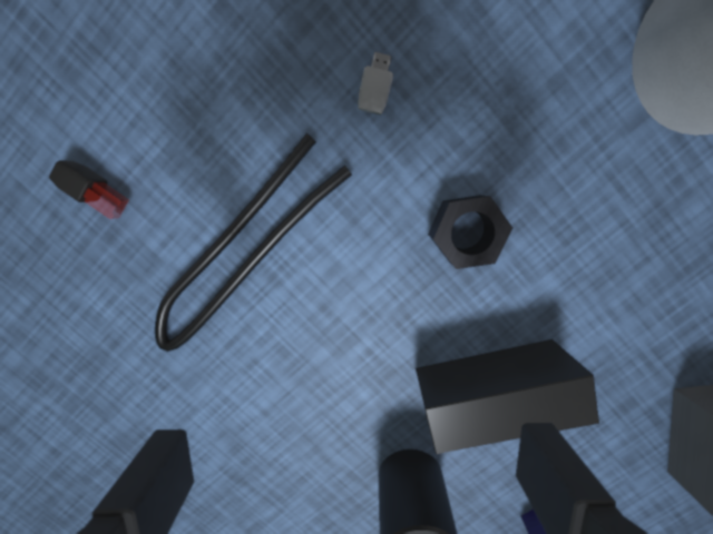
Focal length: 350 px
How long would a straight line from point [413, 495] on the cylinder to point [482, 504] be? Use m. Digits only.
0.072
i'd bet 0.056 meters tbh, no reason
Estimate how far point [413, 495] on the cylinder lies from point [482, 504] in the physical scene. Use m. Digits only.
0.072
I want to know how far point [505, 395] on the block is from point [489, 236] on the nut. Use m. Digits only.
0.074
